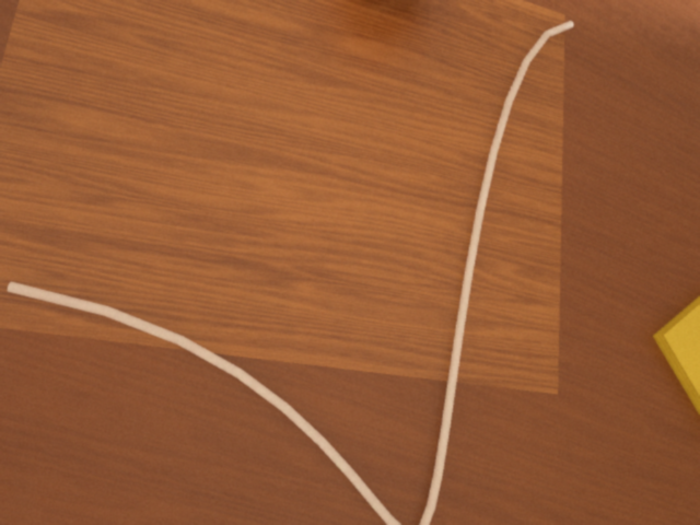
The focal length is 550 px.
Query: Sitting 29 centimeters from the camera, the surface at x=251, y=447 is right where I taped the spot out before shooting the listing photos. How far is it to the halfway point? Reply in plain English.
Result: It works out to 14.5 centimeters.
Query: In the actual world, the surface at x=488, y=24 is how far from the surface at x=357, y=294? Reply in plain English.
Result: 22.2 centimeters
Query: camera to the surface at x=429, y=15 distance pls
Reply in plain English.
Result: 37.7 centimeters.
